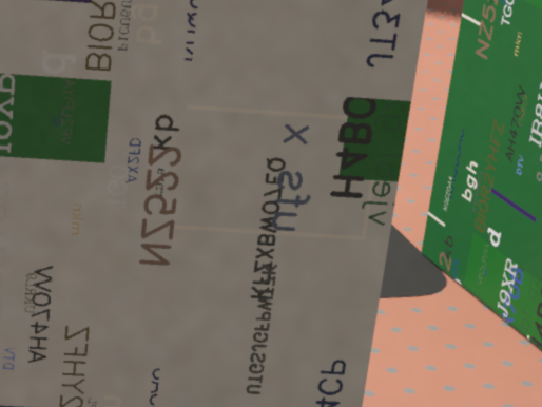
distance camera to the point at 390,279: 52 centimetres
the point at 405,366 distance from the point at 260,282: 26 centimetres
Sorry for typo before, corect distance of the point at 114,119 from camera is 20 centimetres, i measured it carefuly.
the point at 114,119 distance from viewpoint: 20 centimetres
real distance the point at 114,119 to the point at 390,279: 32 centimetres
